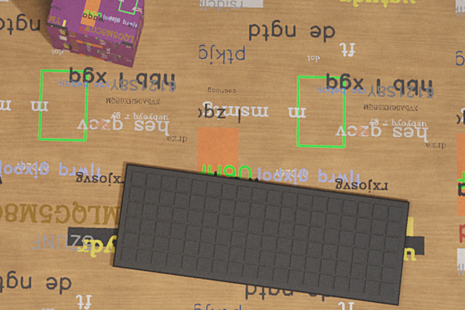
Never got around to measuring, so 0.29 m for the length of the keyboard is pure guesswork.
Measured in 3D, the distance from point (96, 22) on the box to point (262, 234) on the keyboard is 0.35 m.
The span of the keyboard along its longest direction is 0.36 m.
